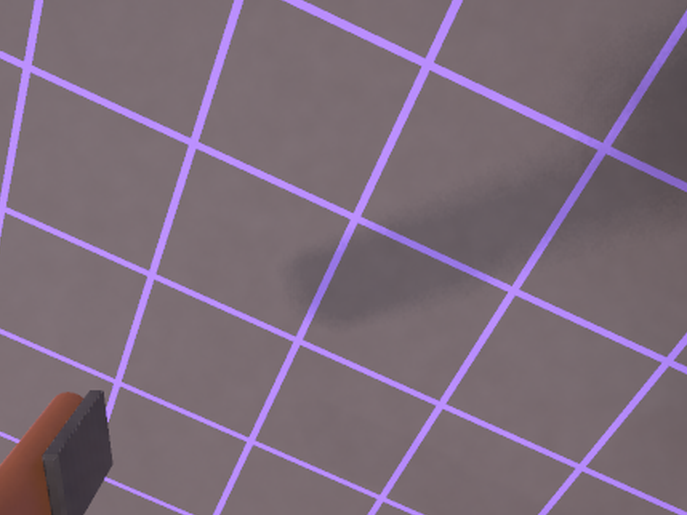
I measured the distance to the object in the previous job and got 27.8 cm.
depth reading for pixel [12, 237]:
12.4 cm
